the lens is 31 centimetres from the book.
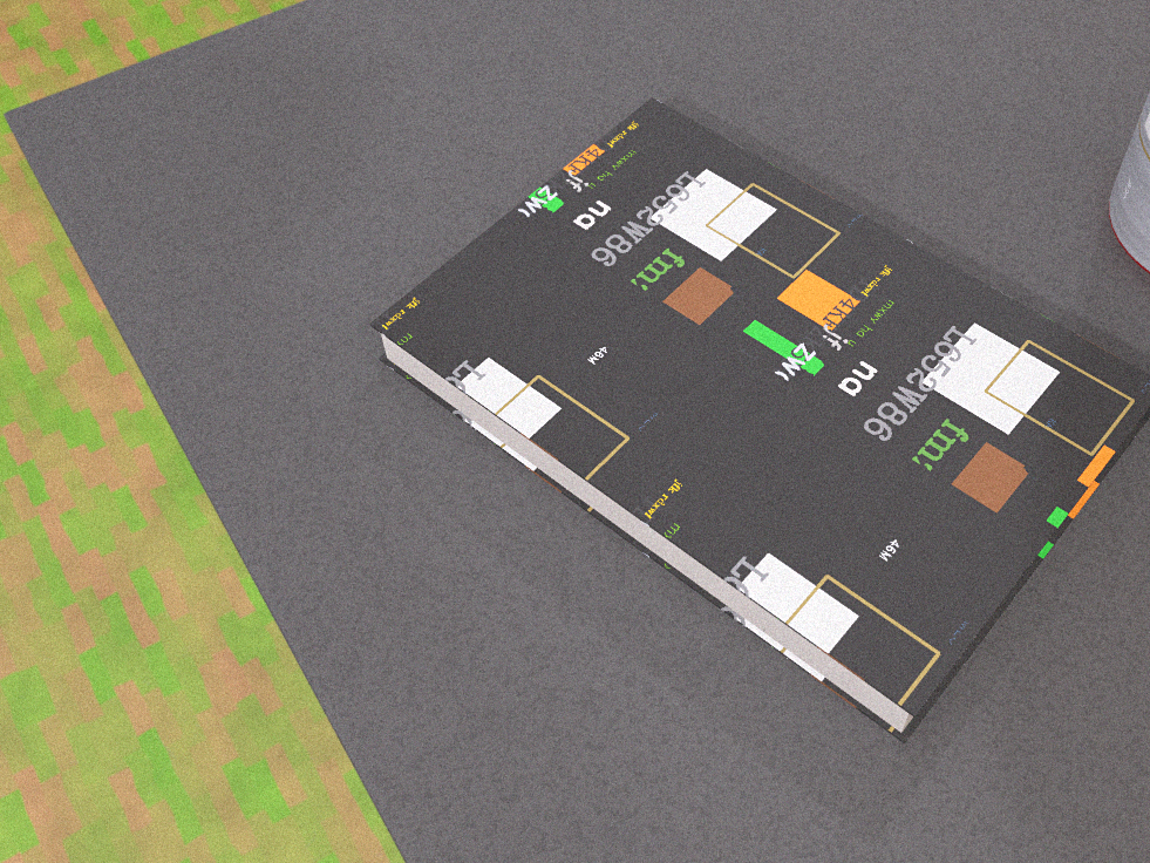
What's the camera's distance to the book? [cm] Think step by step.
Depth ≈ 31.0 cm (given)
Answer: 31.0 cm
